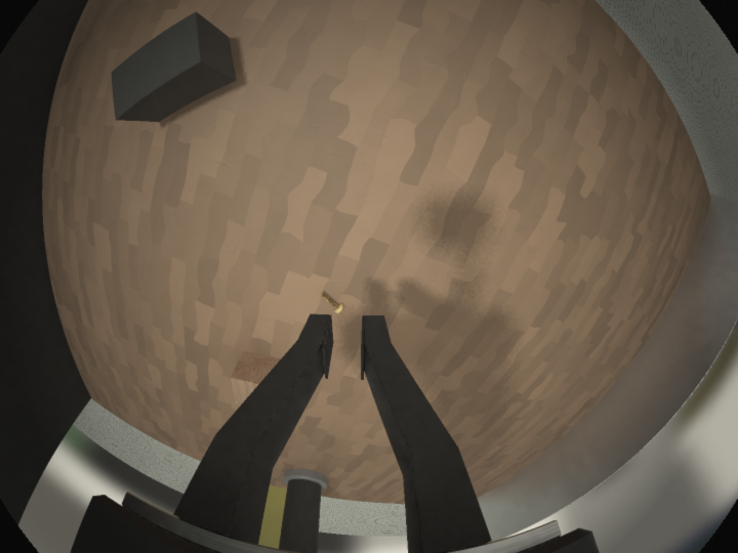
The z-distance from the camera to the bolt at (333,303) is 25 cm.
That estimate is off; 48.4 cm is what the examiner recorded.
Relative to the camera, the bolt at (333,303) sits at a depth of 48.4 cm.
